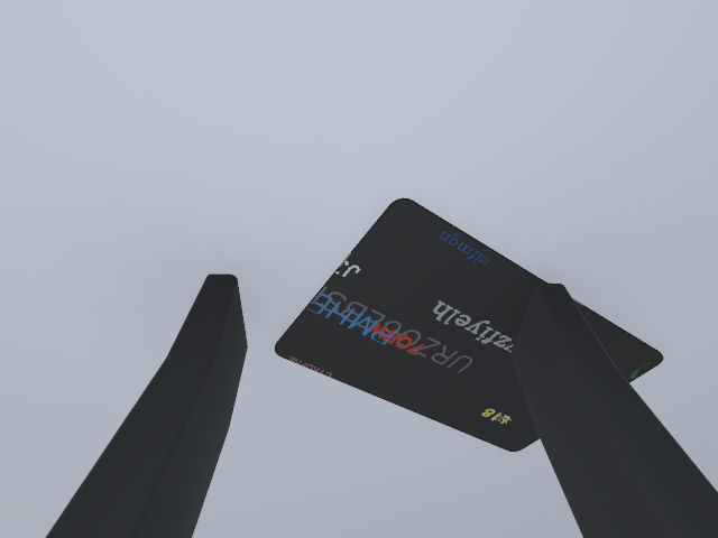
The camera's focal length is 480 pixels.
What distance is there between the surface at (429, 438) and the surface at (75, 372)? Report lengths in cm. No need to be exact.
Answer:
10
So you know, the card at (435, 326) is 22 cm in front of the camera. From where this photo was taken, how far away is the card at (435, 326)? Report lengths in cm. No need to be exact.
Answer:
22
